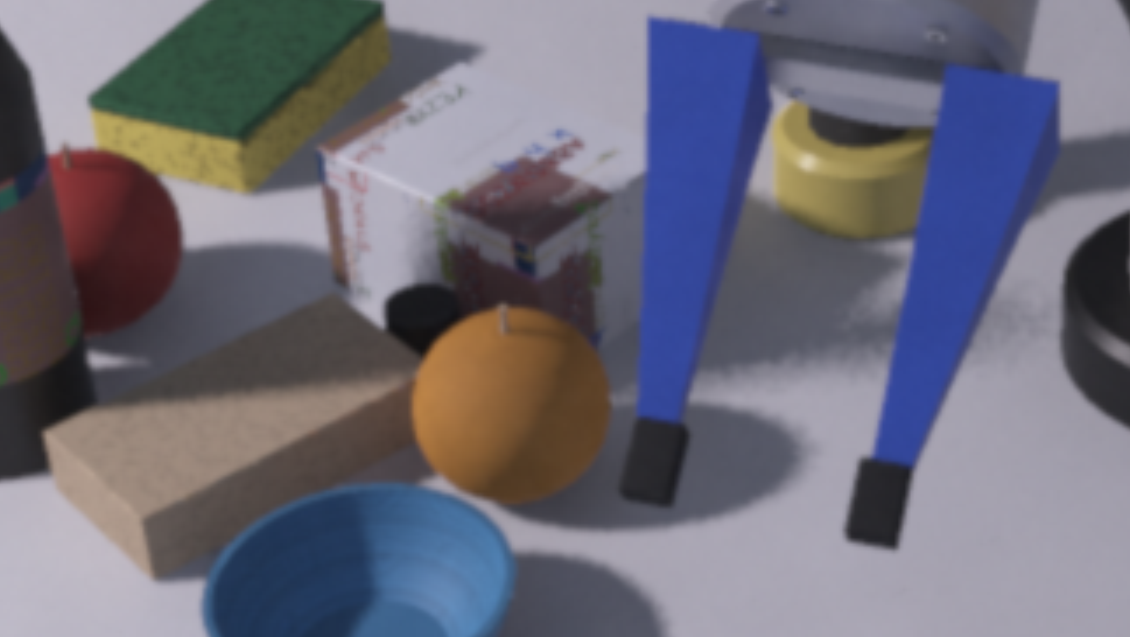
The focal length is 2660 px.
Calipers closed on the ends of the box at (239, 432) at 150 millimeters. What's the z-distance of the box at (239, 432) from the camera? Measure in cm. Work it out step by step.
True size: about 15.0 cm (given)
Edge pixels: (82, 514), (411, 350)
Size in pixels = sqrt((411 - 82)^2 + (514 - 350)^2) = 368 px
Depth = focal length * true size / size in pixels = 2660 * 15.0 / 368 = 108.4 cm
